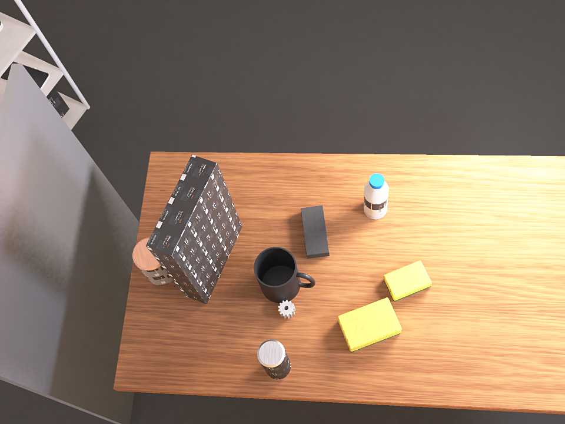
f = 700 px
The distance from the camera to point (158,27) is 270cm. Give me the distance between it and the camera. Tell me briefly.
270cm from the camera.
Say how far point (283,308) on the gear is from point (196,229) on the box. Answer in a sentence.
I get 29cm.
